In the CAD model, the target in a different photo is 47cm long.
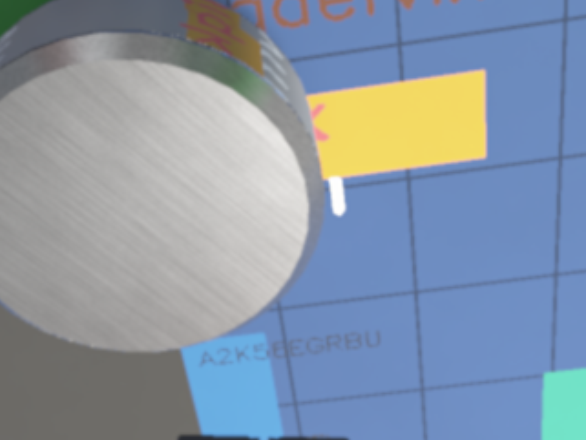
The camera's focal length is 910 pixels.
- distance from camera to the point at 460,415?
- 28.9cm
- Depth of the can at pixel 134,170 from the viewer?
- 18.8cm
